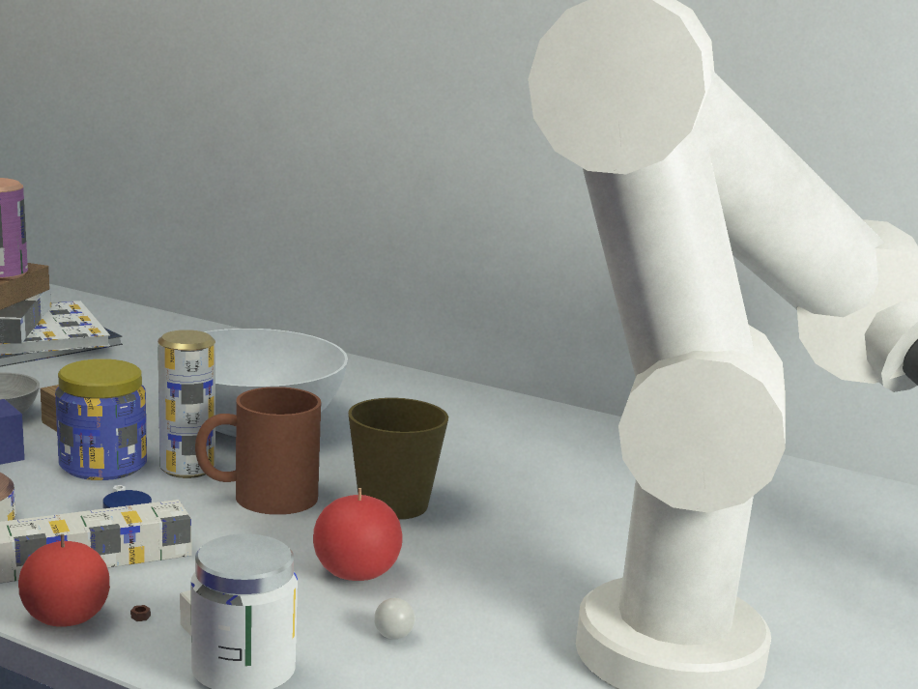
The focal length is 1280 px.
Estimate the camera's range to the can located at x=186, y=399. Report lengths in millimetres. 1189 mm, roughly.
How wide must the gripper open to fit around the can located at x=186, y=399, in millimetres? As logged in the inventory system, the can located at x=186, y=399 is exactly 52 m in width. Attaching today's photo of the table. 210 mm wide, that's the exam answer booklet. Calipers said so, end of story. I think there's been a mix-up: it looks like 52 mm, not 52 m.
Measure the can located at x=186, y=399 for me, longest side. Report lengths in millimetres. 140 mm or so.
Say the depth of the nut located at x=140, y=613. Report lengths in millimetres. Approximately 965 mm.
